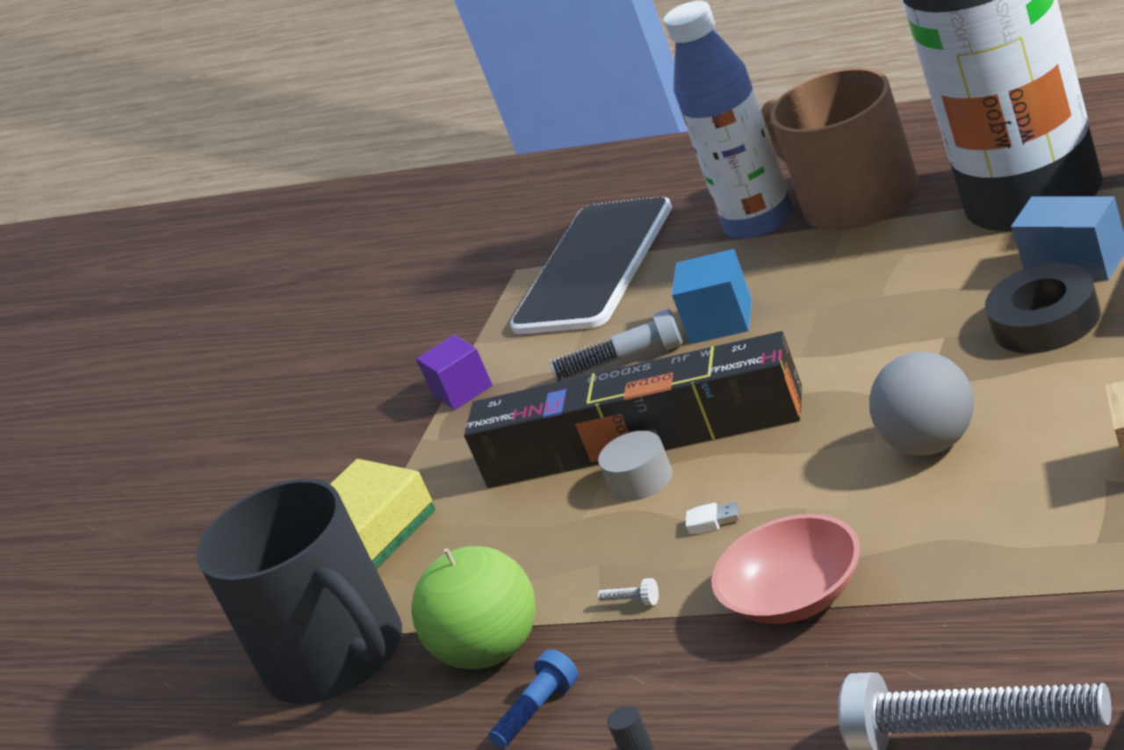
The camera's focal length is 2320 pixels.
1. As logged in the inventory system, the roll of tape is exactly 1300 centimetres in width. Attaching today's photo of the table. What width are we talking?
That 1300 centimetres doesn't fit this picture. I'd estimate 6.2 centimetres.
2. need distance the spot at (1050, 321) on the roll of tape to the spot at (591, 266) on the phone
~36.8 centimetres
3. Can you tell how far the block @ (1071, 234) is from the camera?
~134.7 centimetres
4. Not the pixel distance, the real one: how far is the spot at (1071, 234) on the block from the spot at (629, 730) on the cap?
~42.3 centimetres
